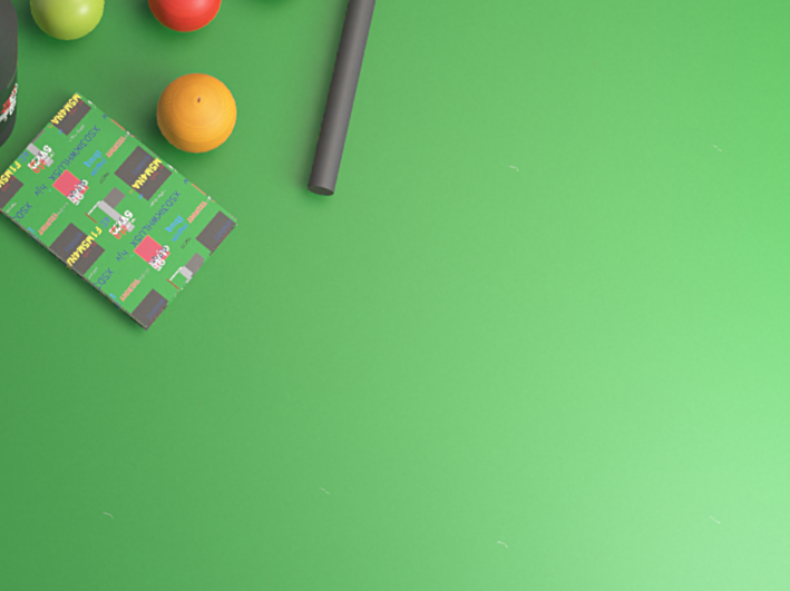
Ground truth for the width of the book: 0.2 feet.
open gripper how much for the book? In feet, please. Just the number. 0.2
